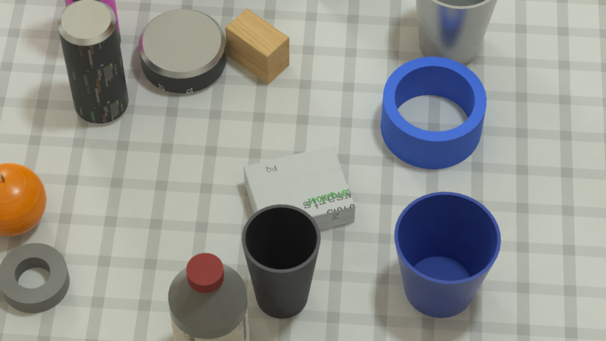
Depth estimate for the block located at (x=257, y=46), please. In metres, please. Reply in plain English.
The range from the camera to the block located at (x=257, y=46) is 1.49 metres.
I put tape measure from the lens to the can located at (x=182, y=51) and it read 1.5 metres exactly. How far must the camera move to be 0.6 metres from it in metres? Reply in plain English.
It works out to 0.9 metres.
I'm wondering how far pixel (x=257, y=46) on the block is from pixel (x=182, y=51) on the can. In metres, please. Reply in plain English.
Taking depth into account, pixel (x=182, y=51) on the can and pixel (x=257, y=46) on the block are 0.07 metres apart.
